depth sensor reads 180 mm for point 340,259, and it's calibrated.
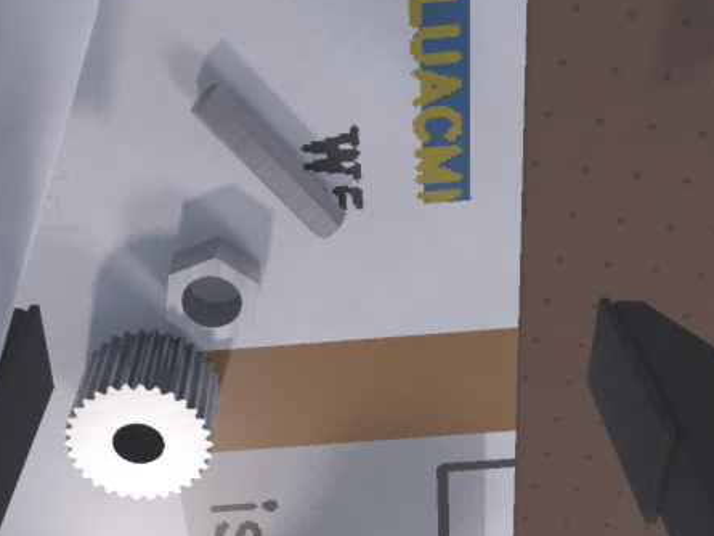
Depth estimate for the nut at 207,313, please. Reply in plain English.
180 mm.
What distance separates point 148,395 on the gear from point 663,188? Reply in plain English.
103 mm
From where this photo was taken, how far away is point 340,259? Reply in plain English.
The depth is 180 mm.
